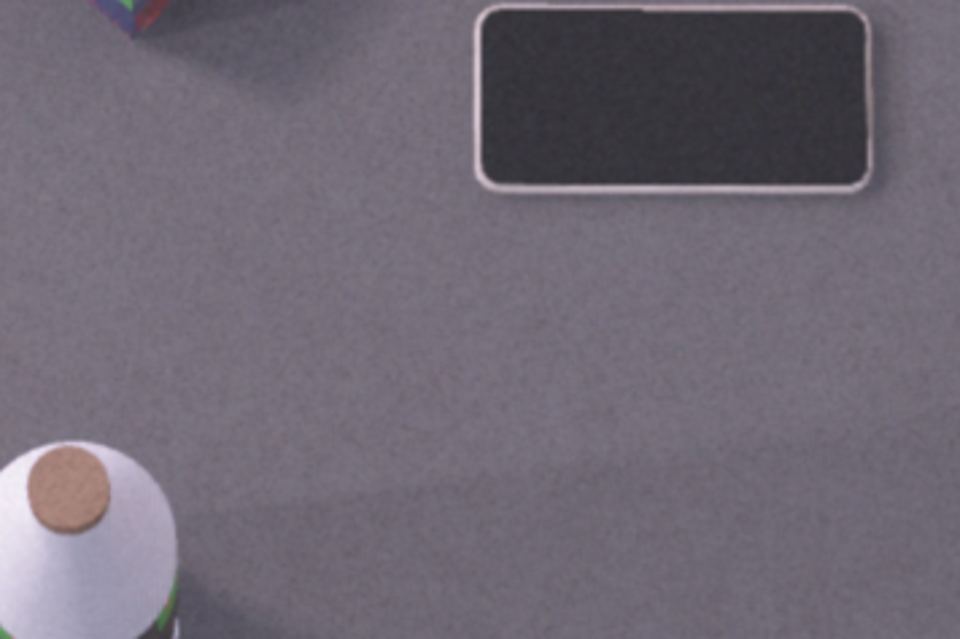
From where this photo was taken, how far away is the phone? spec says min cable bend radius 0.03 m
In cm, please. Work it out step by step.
Real span: about 7.6 cm
Edge pixels: (674, 6), (674, 192)
Span in pixels = 192 - 6 = 186 px
Focal length: about 7410 px
Distance from the camera = focal length * real span / span in pixels = 7410 * 7.6 / 186 = 302.8 cm
